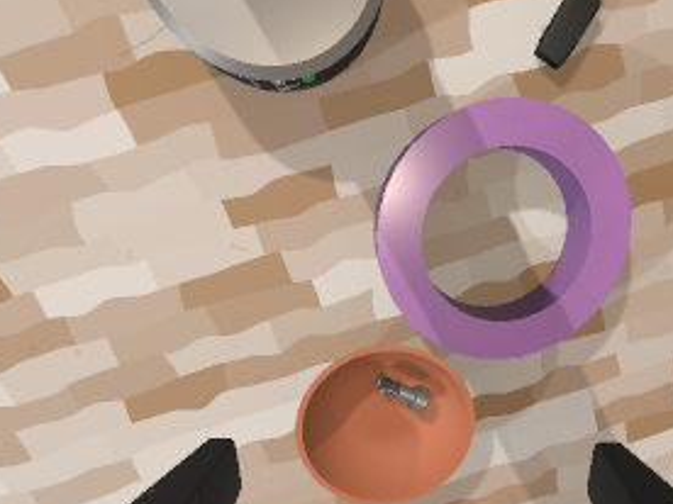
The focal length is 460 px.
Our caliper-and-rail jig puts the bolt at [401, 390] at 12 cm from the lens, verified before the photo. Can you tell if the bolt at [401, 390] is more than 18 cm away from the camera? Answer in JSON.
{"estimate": false}

